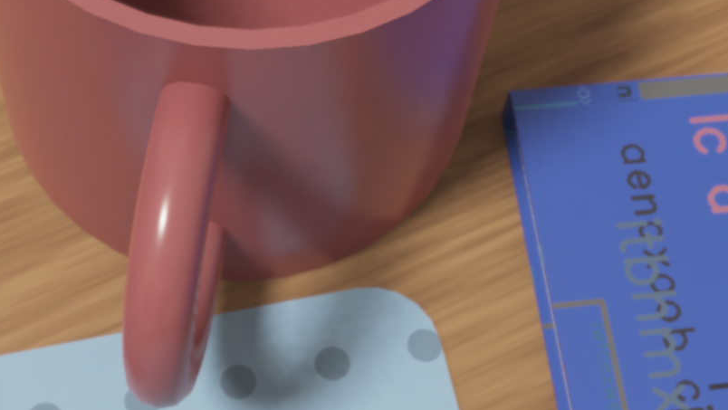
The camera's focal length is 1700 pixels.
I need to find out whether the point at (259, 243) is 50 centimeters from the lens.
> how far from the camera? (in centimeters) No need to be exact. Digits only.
28
